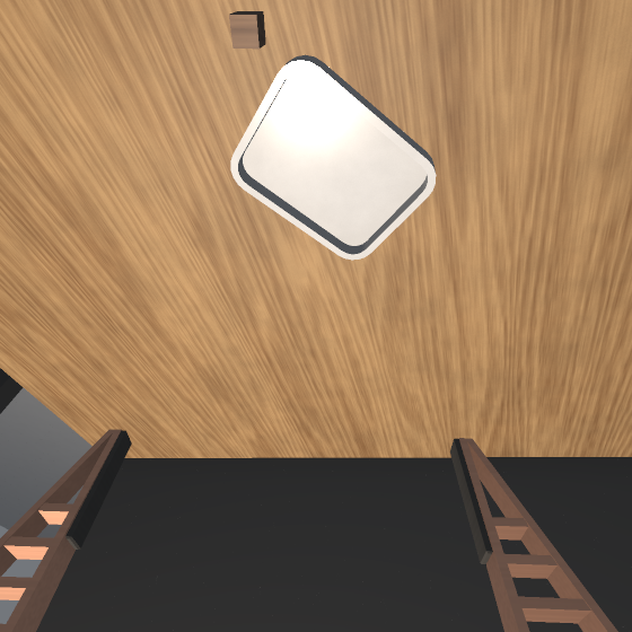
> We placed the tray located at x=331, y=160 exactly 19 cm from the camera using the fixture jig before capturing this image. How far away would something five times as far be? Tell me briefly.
It works out to 95 cm.
